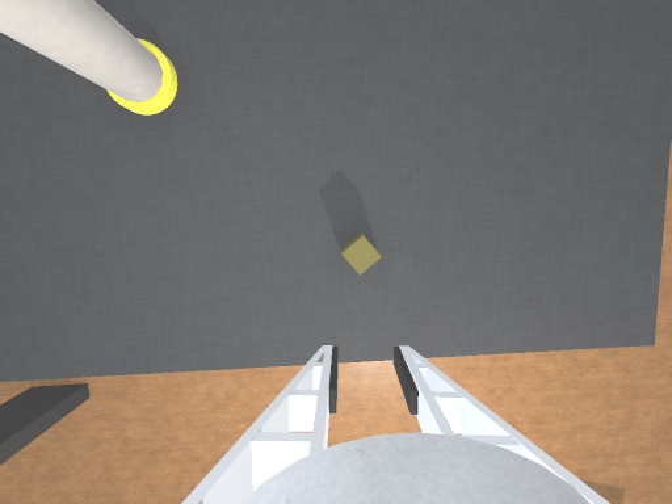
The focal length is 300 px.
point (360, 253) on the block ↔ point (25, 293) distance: 0.5 metres.
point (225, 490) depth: 0.06 metres.
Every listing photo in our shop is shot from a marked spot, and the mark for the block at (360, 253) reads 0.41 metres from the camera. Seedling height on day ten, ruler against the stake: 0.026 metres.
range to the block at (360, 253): 0.41 metres.
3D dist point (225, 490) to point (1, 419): 1.69 metres.
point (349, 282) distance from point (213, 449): 1.4 metres.
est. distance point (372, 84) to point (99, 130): 0.39 metres.
